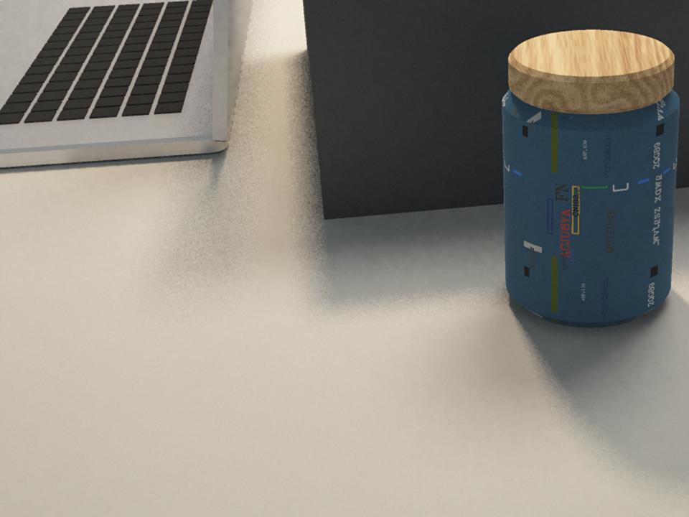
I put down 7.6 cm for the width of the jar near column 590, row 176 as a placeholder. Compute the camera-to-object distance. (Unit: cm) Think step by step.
Real size ≈ 7.0 cm
Opposite edges: (503, 179), (675, 179)
Apparent size = 675 − 503 = 172 px
Focal length ≈ 1230 px
Distance = focal length × real size / apparent size = 1230 × 7.0 / 172 = 50.1 cm
